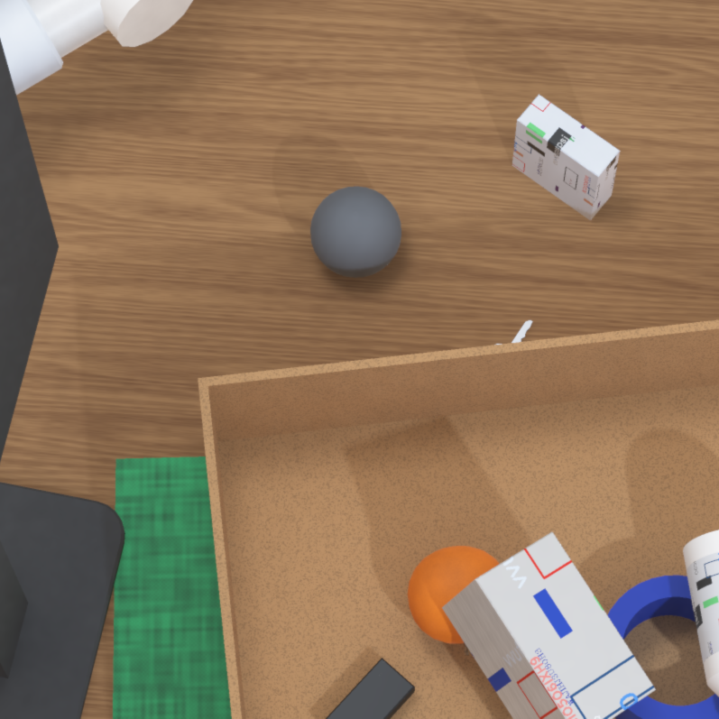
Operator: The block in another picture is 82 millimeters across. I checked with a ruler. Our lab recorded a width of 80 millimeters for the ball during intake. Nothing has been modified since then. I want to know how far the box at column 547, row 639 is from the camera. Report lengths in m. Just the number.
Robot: 2.15
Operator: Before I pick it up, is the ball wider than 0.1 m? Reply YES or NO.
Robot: NO
